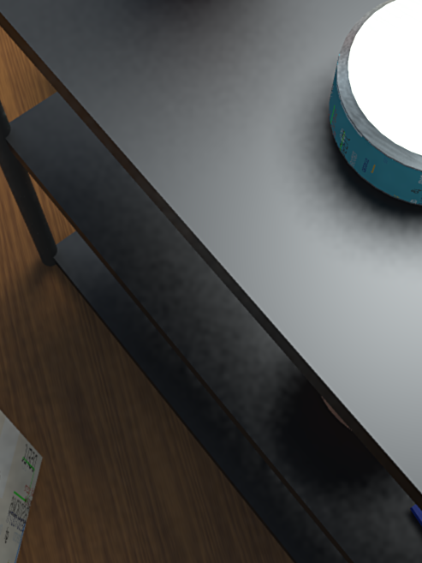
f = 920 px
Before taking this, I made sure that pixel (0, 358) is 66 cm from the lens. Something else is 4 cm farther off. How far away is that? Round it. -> 70 cm
